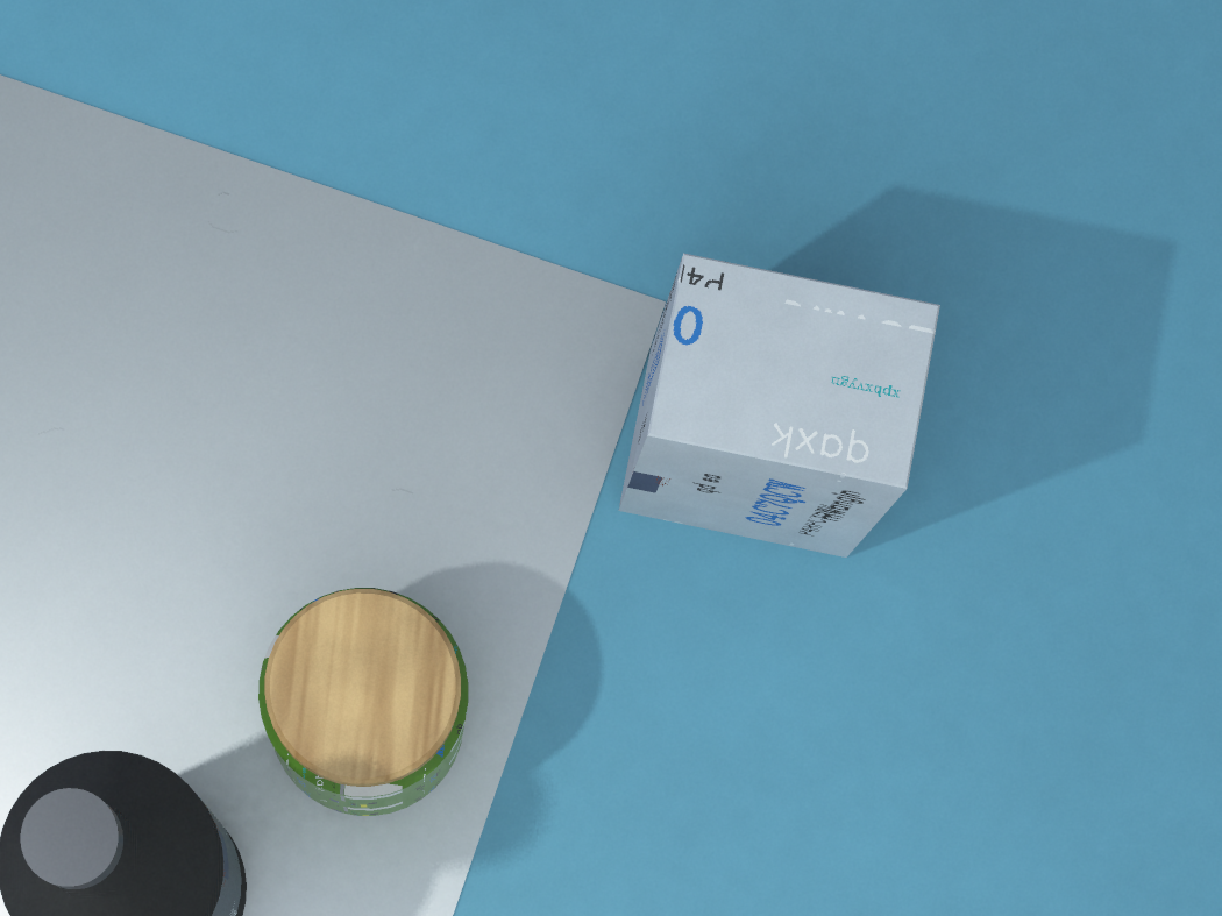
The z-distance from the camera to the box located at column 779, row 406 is 108.7 cm.
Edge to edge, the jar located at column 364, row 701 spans 7.7 cm.
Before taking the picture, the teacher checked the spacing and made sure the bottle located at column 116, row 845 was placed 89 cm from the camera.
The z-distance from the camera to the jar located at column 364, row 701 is 107.7 cm.
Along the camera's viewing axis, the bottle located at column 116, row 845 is 89 cm out.
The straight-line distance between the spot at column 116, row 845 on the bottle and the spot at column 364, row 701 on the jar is 20.3 cm.
